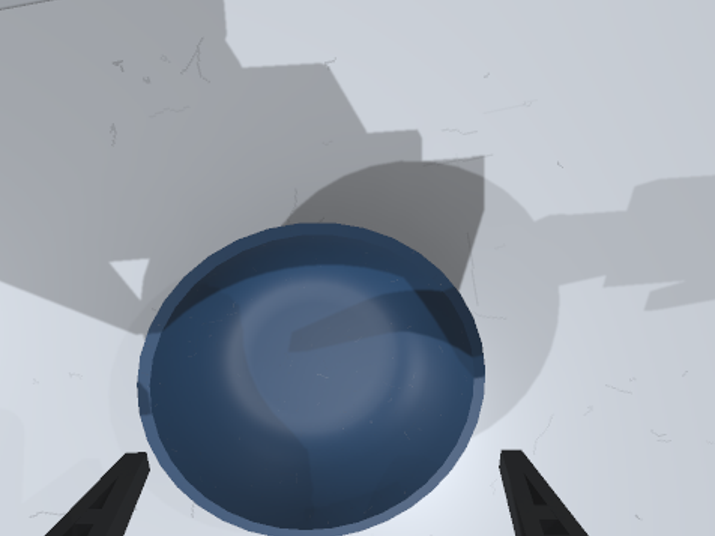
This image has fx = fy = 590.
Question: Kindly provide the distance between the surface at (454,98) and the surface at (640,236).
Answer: 7 cm

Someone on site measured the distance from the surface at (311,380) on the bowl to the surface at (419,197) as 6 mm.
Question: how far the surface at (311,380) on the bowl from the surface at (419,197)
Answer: I think there's been a mix-up: it looks like 6 cm, not 6 mm.

